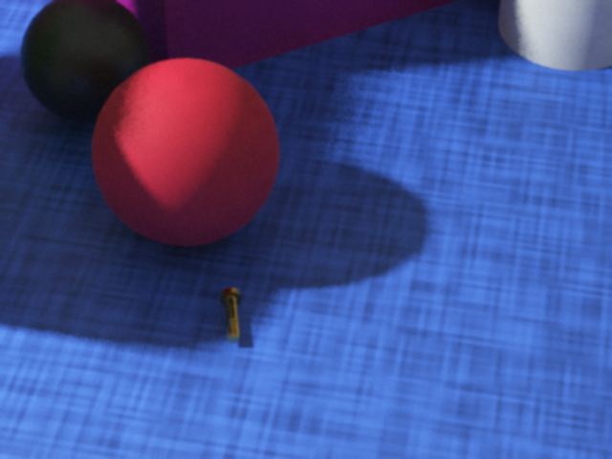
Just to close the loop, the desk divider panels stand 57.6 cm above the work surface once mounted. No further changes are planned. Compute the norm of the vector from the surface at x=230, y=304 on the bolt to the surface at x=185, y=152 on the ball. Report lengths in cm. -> 5.7cm
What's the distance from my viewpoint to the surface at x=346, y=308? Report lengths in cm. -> 54.3cm
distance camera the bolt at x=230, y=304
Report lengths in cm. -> 53.6cm
